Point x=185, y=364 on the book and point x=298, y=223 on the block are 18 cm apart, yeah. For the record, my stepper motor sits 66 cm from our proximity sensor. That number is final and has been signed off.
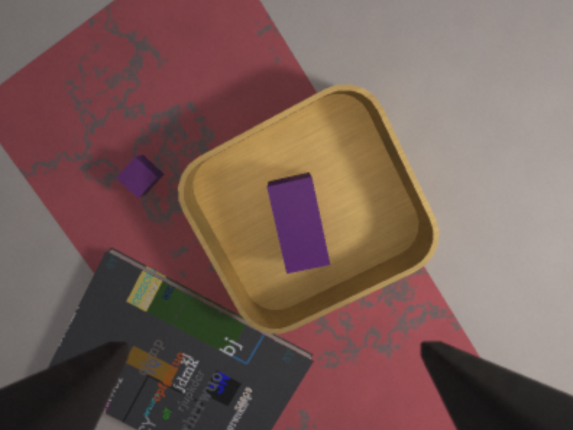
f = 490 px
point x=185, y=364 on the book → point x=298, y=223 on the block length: 18 cm
